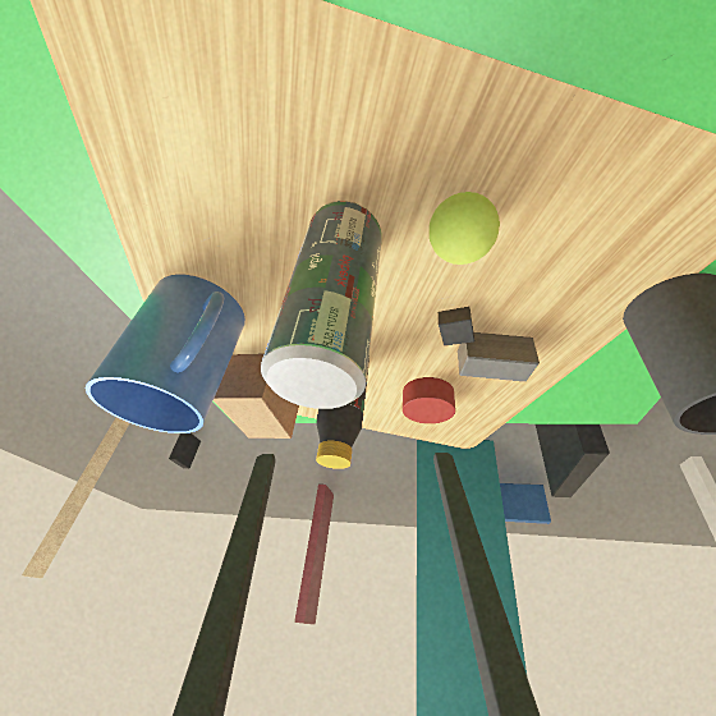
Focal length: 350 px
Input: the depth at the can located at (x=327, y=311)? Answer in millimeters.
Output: 167 millimeters
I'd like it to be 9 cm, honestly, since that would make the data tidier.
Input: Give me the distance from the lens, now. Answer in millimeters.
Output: 167 millimeters
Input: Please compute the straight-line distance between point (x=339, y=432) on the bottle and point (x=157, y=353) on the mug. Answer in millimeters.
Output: 153 millimeters
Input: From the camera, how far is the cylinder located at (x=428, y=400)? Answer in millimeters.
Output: 371 millimeters
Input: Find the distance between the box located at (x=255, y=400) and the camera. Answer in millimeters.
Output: 347 millimeters
